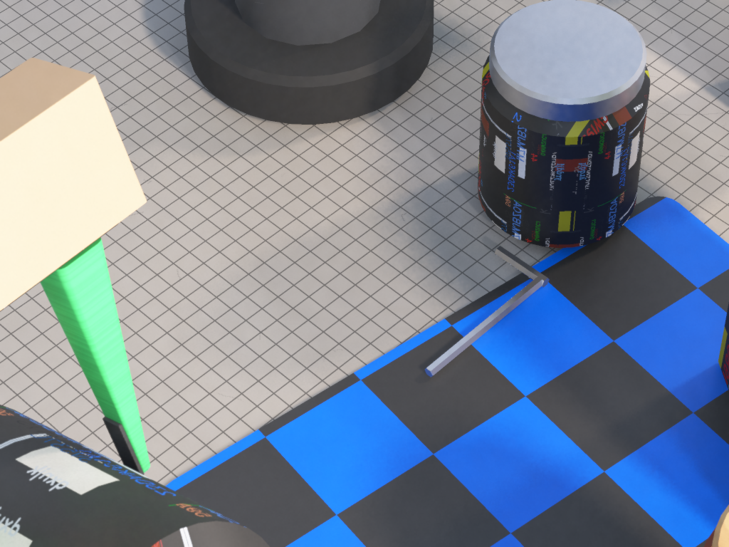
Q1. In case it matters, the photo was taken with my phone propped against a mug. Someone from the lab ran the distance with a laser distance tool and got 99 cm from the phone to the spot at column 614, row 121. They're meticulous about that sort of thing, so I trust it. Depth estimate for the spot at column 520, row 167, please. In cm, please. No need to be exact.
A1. ~101 cm

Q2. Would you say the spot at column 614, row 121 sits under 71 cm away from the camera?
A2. No

